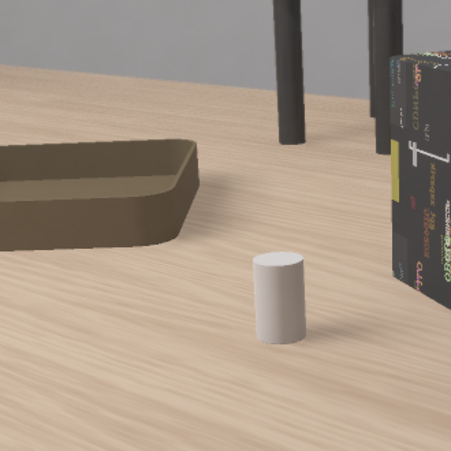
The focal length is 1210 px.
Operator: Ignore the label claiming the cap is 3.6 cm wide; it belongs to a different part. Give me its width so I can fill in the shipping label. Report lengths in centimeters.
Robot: 1.6 cm
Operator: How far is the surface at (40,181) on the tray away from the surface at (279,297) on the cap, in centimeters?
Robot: 29.7 cm
